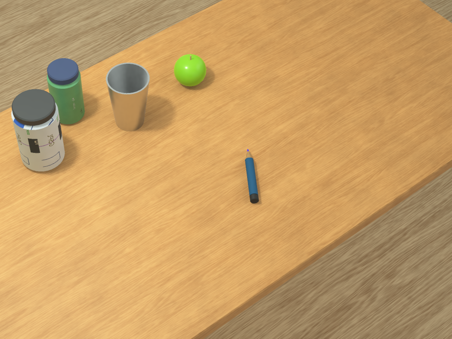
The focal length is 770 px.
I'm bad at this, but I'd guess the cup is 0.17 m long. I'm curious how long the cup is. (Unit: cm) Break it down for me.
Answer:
Distance from the camera ≈ 141.9 cm
Endpoints: (124, 63), (139, 128)
Size in the image = sqrt((139 - 124)^2 + (128 - 63)^2) = 67 px
Physical size = distance from the camera * size in the image / focal length = 141.9 * 67 / 770 = 12.3 cm
